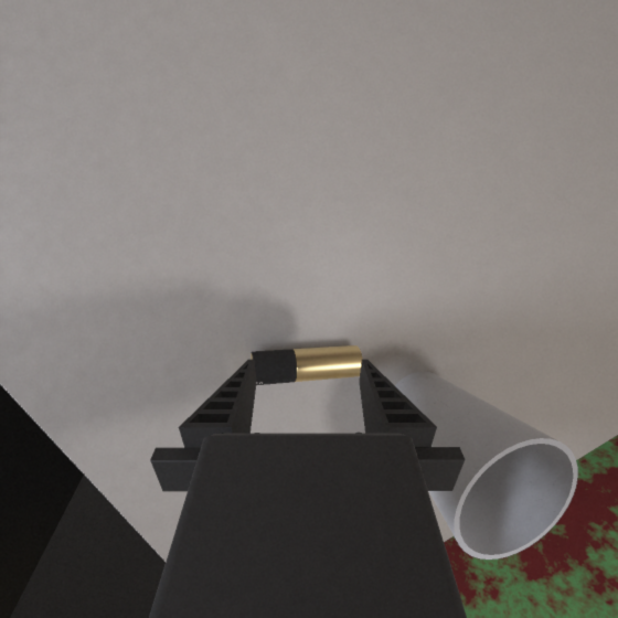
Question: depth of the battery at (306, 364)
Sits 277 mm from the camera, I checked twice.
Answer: 277 mm

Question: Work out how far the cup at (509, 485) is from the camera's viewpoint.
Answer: 279 mm

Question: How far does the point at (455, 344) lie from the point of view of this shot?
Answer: 343 mm

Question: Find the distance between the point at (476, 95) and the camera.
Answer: 278 mm

